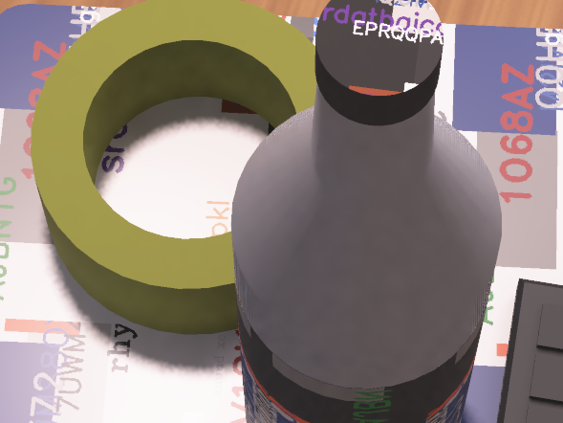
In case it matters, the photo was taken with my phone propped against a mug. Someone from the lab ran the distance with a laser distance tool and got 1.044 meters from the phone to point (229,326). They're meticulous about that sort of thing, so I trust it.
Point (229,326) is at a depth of 1.044 meters.
